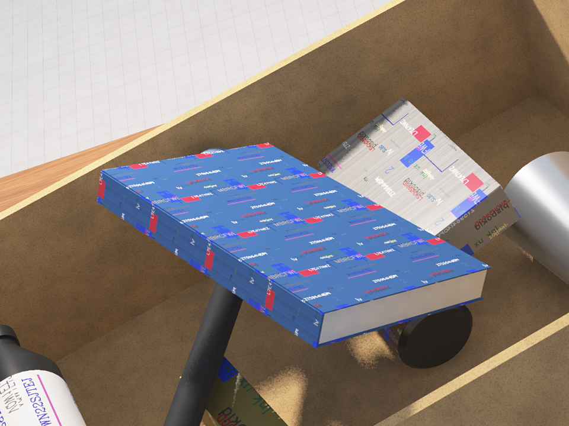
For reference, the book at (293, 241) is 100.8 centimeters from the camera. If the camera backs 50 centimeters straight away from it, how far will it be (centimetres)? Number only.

150.8

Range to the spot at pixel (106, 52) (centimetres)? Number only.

312.9

